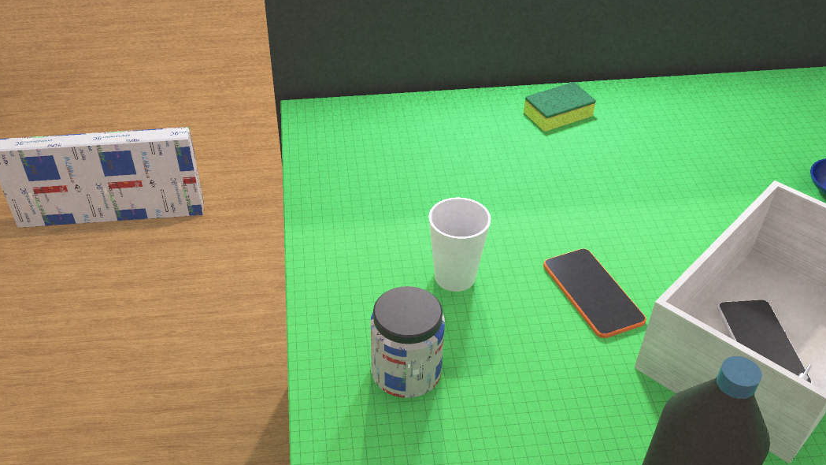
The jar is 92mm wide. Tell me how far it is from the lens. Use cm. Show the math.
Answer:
Physical size ~ 9.2 cm (your figure)
Endpoints: (371, 342), (442, 342)
Size in pixels = 442 - 371 = 71 px
Focal length ~ 860 px
Distance from the camera = focal length * physical size / size in pixels = 860 * 9.2 / 71 = 111.4 cm
